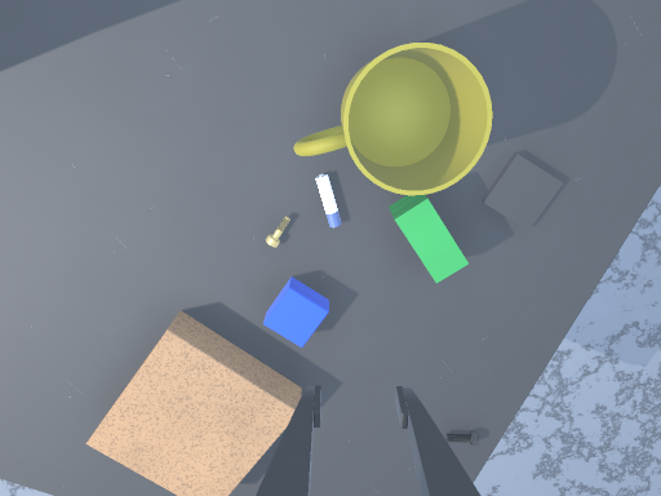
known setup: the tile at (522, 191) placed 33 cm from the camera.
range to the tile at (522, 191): 33 cm
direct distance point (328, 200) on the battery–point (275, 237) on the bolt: 4.4 cm
